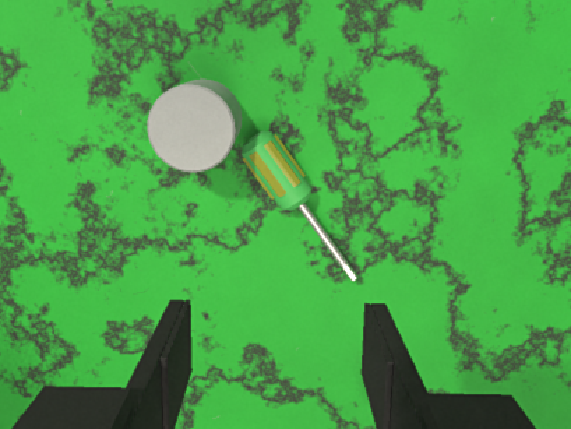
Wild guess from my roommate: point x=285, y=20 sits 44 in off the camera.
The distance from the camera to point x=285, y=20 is 10 in.
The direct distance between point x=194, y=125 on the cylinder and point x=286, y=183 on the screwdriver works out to 2 in.
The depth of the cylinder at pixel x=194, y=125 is 9 in.
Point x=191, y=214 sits 11 in from the camera.
